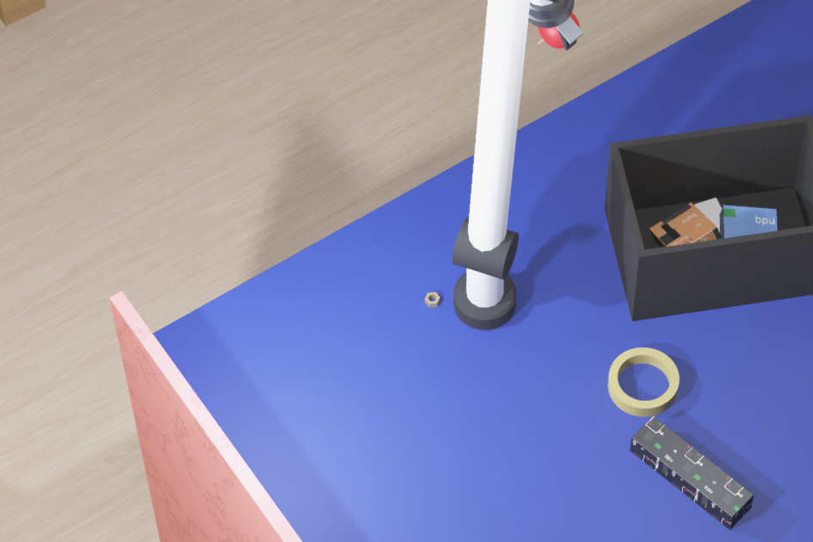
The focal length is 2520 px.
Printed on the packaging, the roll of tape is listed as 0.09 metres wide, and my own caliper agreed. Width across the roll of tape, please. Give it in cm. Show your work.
Actual size ≈ 9.0 cm (your figure)
No estimate is needed, so the answer is 9.0 cm.
